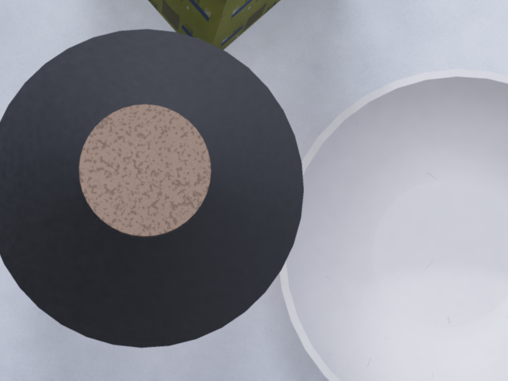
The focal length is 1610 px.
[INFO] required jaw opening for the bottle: 3.4 inches
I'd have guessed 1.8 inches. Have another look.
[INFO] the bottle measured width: 3.4 inches
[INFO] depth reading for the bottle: 14.4 inches
